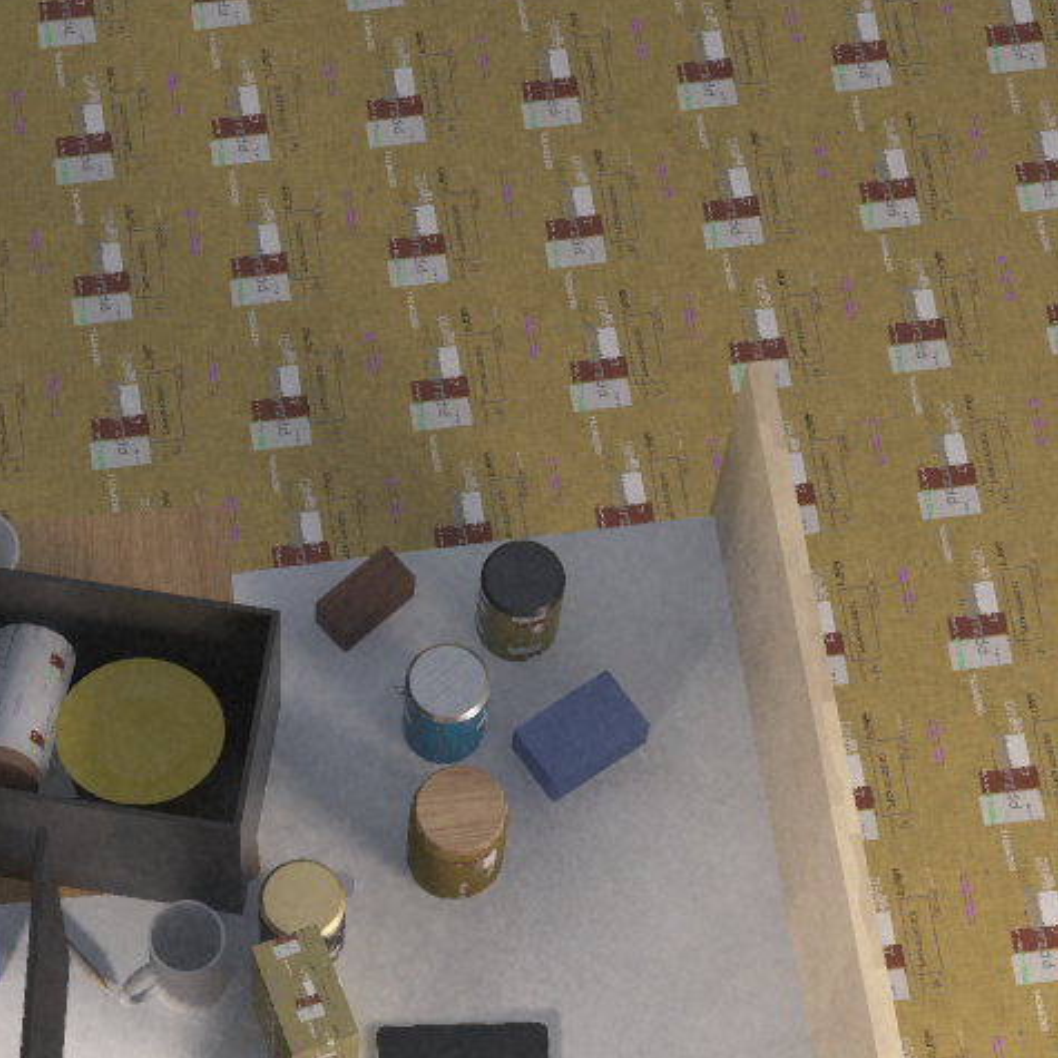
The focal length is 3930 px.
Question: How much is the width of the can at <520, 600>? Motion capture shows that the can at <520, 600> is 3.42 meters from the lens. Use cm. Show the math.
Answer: Distance from the camera = 342.0 cm (as stated)
Endpoints: (479, 593), (561, 607)
Size in pixels = sqrt((561 - 479)**2 + (607 - 593)**2) = 83 px
Real size = distance from the camera * size in pixels / focal length = 342.0 * 83 / 3930 = 7.2 cm
